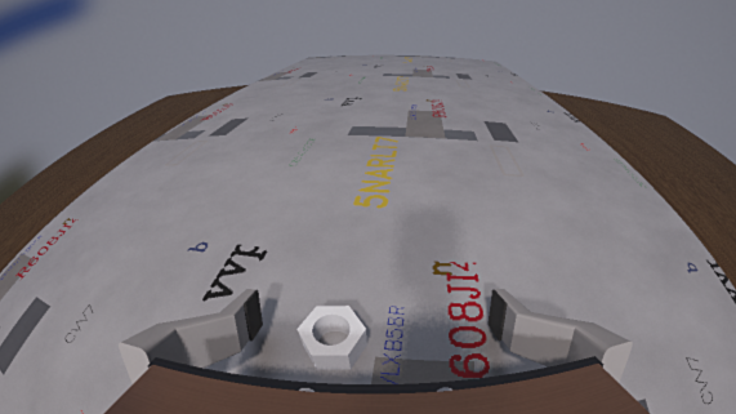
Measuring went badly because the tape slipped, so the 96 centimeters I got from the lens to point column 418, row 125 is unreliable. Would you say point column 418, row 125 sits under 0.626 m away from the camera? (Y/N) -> Y
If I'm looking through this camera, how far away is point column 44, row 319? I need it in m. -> 0.128 m
